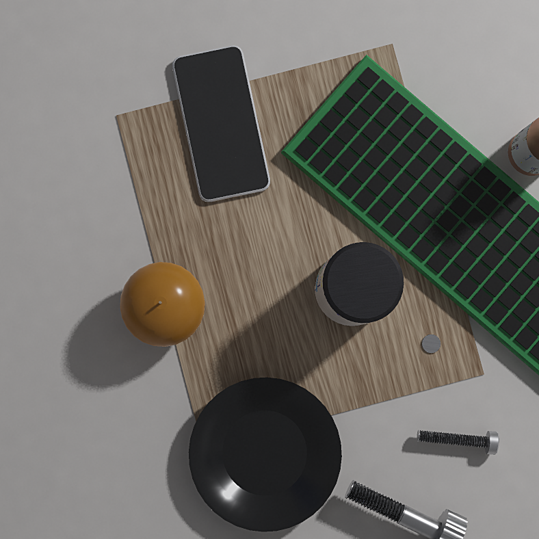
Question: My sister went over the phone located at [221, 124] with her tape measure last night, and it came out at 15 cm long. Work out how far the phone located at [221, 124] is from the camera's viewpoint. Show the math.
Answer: True size ≈ 15.0 cm (given)
Edge pixels: (206, 51), (236, 196)
Size in pixels = √((236 − 206)² + (196 − 51)²) = 148 px
Focal length ≈ 1230 px
Distance = focal length × true size / size in pixels = 1230 × 15.0 / 148 = 124.7 cm
